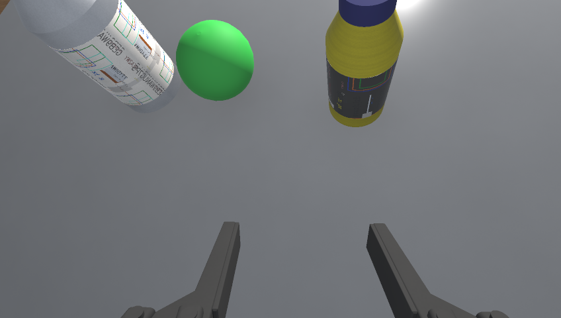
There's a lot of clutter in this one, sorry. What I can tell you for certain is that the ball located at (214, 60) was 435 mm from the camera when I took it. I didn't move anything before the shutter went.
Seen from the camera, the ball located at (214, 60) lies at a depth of 435 mm.
